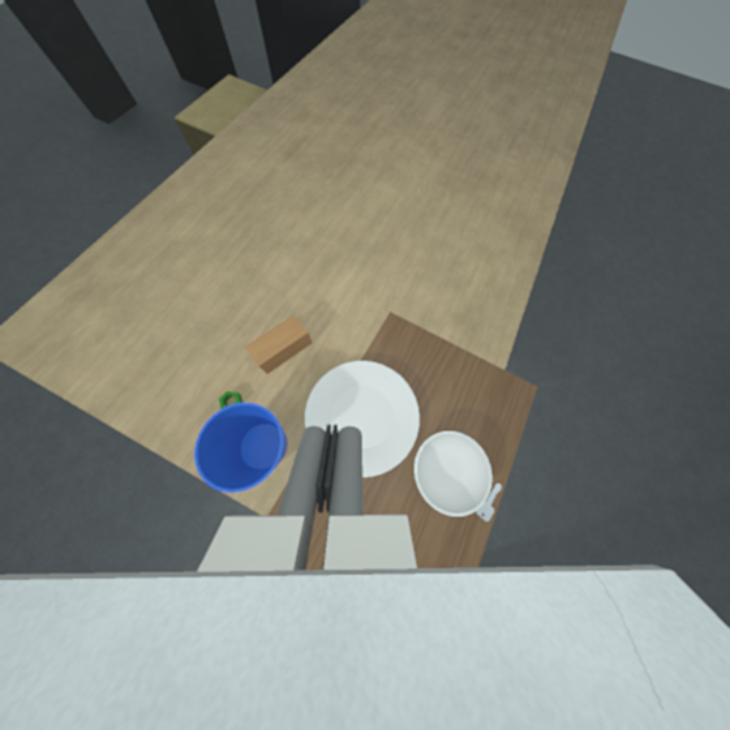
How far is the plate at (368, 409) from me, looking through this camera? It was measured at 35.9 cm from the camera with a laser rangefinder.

35.9 cm

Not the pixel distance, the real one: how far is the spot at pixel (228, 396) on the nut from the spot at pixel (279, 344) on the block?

10.4 cm

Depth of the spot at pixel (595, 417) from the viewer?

129.5 cm

